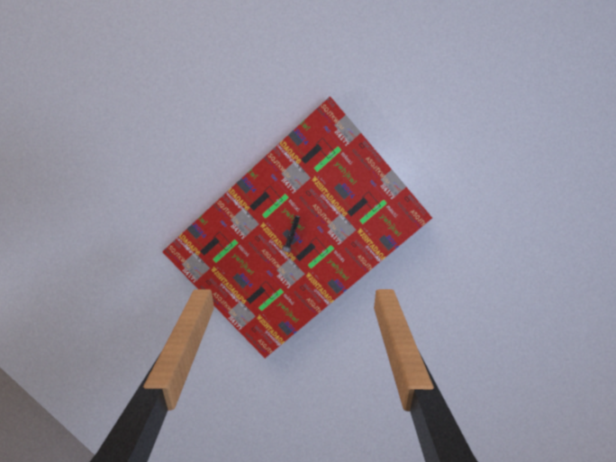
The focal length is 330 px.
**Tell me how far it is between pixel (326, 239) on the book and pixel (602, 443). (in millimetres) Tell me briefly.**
Around 383 mm, point to point.

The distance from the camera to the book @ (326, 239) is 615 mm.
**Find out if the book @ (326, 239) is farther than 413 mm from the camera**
yes

